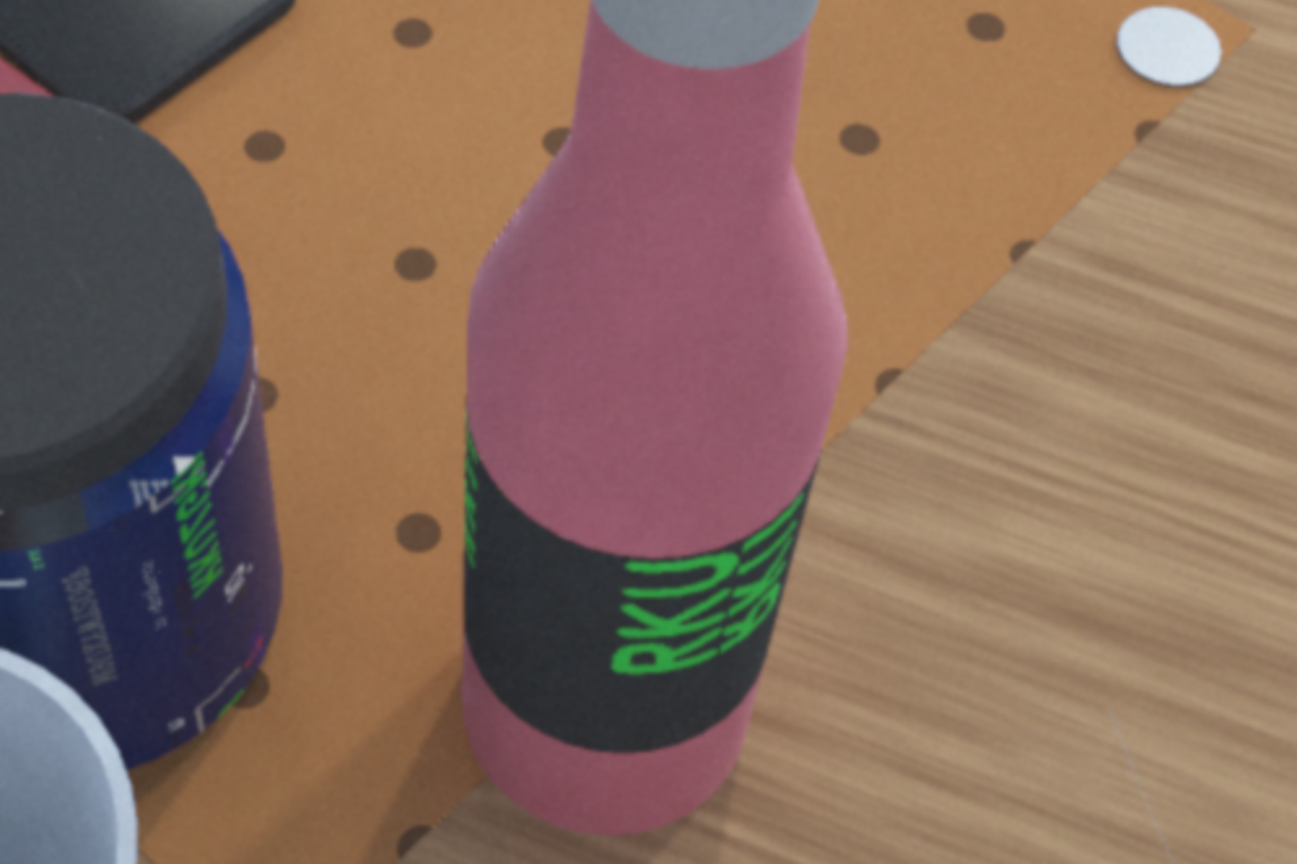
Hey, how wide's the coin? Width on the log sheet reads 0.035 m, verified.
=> 0.035 m
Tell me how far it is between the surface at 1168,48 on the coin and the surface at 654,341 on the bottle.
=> Straight line: 0.41 m.
